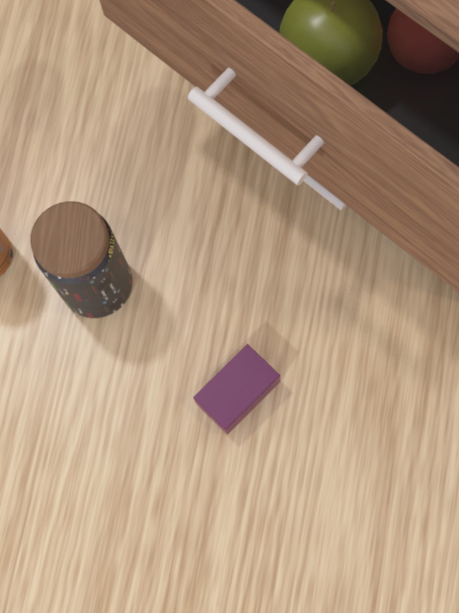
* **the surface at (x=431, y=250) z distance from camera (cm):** 70
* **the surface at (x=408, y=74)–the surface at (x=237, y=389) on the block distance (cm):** 30
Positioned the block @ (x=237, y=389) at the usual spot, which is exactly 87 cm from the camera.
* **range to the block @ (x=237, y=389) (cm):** 87
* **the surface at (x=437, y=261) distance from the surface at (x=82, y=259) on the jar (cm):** 28
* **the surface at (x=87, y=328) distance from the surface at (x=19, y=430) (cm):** 11
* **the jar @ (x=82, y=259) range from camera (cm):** 80
